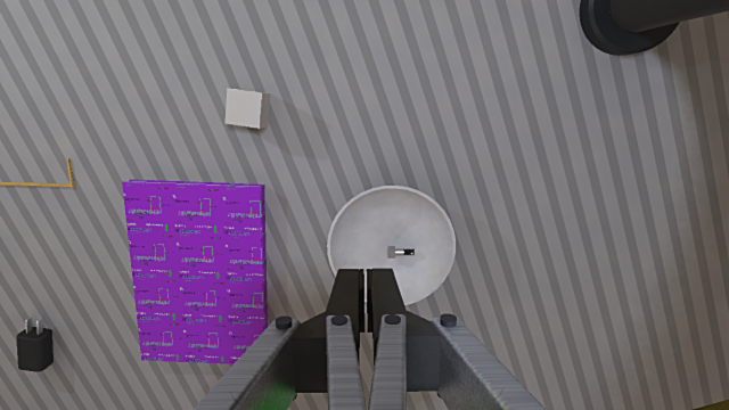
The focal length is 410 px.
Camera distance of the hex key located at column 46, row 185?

17.2 inches

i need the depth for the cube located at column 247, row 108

15.2 inches

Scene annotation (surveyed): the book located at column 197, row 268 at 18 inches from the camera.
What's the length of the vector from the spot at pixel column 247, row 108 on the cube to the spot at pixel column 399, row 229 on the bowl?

8 inches

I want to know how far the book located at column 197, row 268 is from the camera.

18 inches

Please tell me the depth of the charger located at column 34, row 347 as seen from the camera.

18.7 inches

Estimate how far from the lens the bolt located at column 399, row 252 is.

17.7 inches

